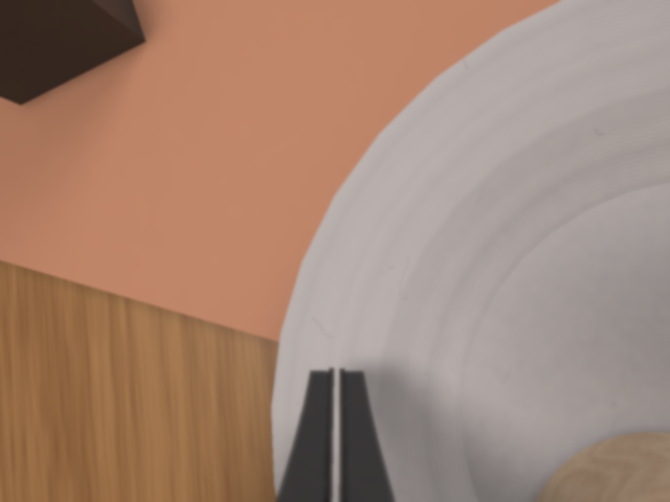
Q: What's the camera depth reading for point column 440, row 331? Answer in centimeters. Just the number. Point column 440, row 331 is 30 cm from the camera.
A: 30
